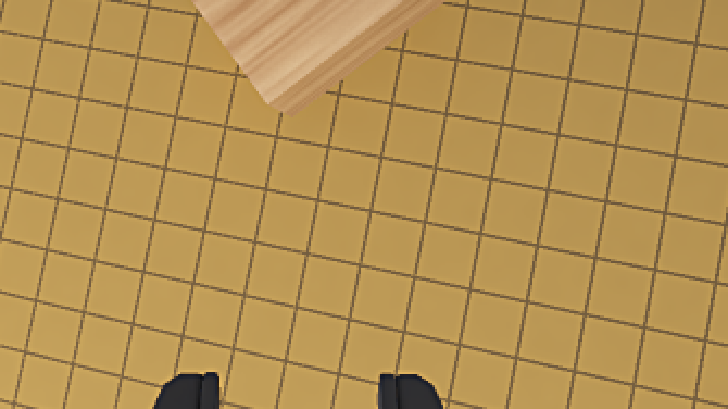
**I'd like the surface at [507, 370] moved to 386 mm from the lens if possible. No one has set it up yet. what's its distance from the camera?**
199 mm

